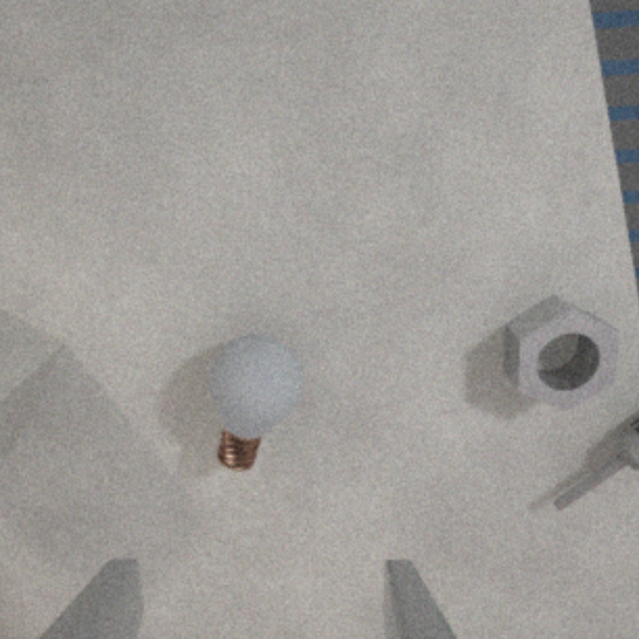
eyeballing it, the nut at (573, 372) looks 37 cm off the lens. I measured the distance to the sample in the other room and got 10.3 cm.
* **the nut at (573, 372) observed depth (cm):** 20.4
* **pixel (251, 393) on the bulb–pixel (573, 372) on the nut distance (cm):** 11.3
